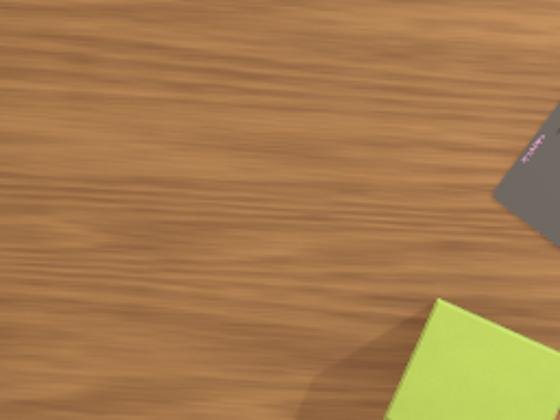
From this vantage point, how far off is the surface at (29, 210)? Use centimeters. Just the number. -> 42.7
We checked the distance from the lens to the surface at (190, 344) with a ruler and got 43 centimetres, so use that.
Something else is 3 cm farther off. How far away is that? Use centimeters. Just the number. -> 46
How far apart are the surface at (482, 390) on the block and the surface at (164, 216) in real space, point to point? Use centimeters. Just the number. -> 15.9
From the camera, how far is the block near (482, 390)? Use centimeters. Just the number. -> 37.1
